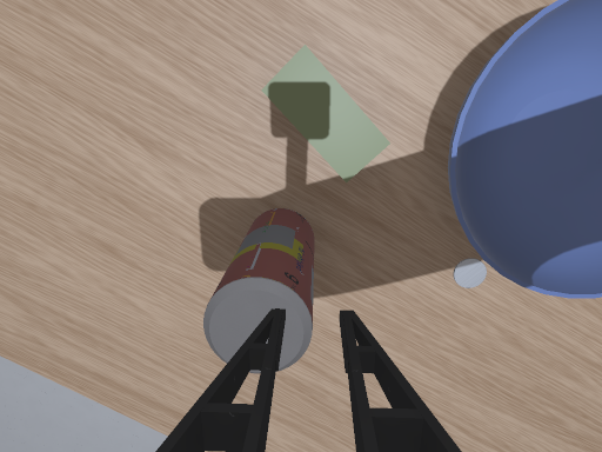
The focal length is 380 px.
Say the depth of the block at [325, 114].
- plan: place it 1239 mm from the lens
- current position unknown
257 mm
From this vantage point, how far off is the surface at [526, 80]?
257 mm
